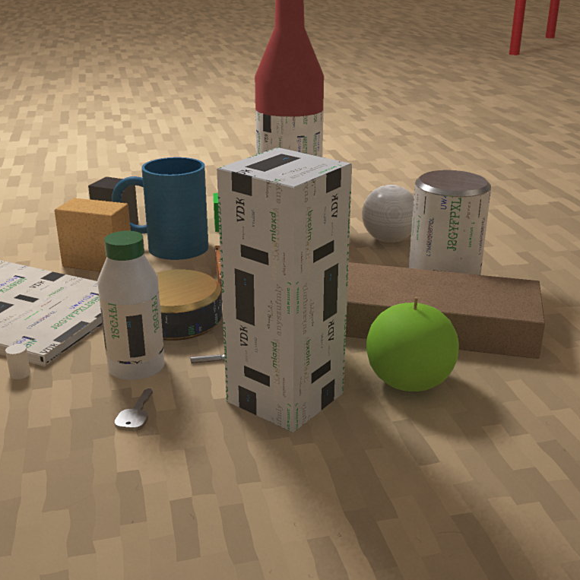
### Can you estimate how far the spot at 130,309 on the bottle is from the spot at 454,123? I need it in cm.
96.6 centimetres

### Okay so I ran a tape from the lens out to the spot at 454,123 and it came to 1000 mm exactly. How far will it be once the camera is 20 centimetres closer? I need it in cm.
80 centimetres

